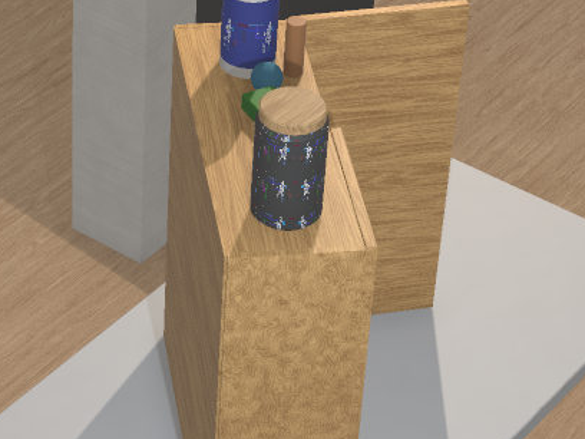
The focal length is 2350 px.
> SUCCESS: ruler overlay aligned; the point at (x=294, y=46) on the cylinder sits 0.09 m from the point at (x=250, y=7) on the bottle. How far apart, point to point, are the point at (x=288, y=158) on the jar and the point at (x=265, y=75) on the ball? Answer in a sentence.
Between the point at (x=288, y=158) on the jar and the point at (x=265, y=75) on the ball, the distance is 0.31 m.
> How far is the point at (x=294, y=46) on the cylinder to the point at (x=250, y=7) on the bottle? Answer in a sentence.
Going straight from the point at (x=294, y=46) on the cylinder to the point at (x=250, y=7) on the bottle covers 0.09 m.
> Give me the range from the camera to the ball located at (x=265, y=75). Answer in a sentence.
The camera is separated from the ball located at (x=265, y=75) by 3.18 m.
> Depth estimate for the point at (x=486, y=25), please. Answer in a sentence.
The point at (x=486, y=25) is at a depth of 6.2 m.
